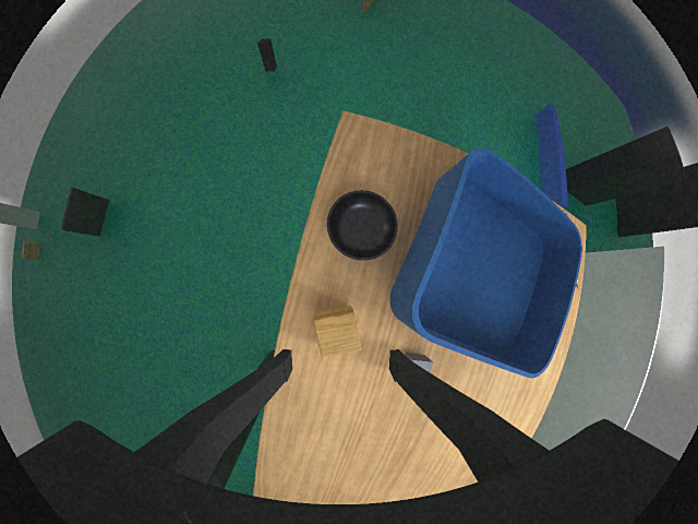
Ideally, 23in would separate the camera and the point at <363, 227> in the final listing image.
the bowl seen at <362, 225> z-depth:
11in.
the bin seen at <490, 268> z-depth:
12in.
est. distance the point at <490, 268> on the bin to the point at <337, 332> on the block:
9in.
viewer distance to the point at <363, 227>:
11in.
